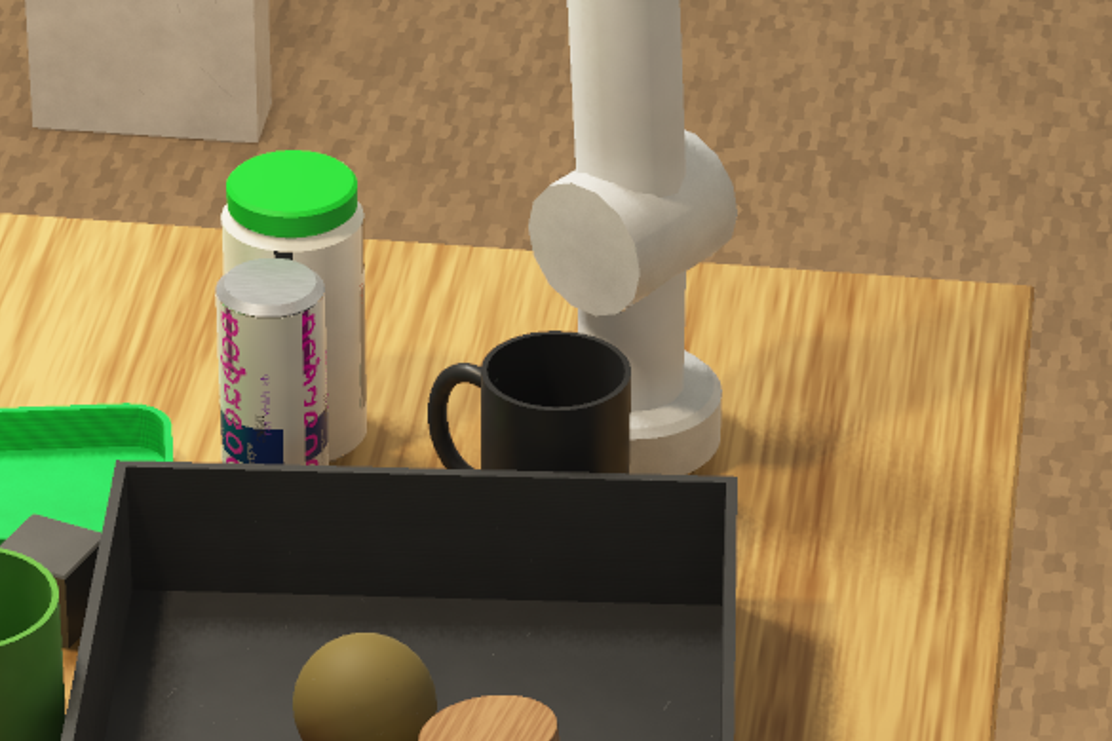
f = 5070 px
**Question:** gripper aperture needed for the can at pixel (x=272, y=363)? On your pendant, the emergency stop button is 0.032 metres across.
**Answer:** 0.05 metres

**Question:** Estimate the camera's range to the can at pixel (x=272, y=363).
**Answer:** 2.47 metres

